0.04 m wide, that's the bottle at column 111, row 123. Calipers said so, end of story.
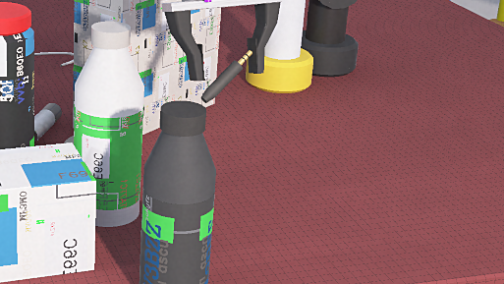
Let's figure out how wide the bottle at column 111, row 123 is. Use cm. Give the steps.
Real size ≈ 4.0 cm (given)
Answer: 4.0 cm
